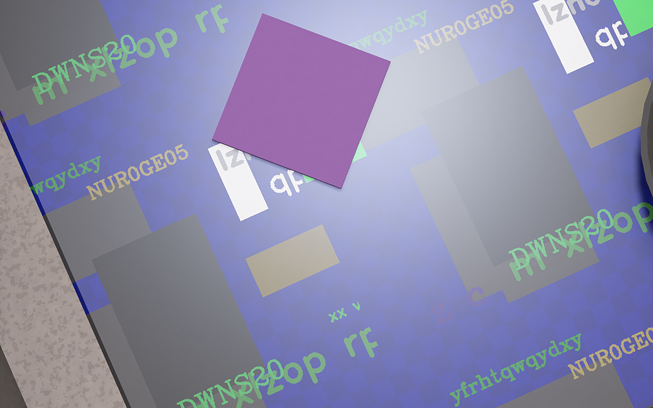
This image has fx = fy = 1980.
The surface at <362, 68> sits 0.926 meters from the camera.
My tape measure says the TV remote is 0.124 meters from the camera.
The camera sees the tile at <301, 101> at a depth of 0.923 meters.
